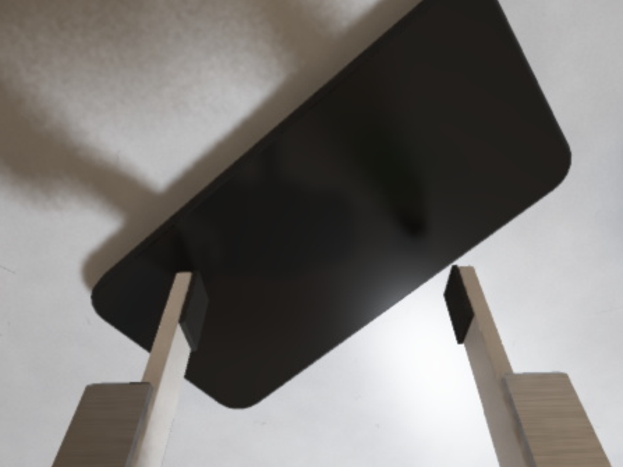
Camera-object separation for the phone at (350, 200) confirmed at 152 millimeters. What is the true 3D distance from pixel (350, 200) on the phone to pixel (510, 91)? 68 millimeters.
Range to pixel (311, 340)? 176 millimeters.
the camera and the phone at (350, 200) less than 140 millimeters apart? No.
